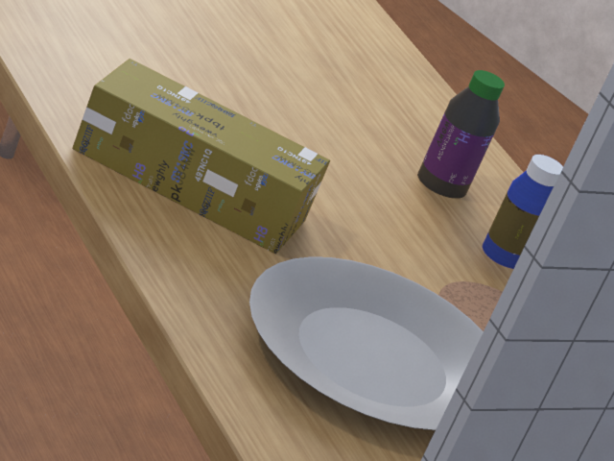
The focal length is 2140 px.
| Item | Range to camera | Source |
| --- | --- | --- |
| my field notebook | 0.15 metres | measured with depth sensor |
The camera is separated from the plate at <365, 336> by 1.7 metres.
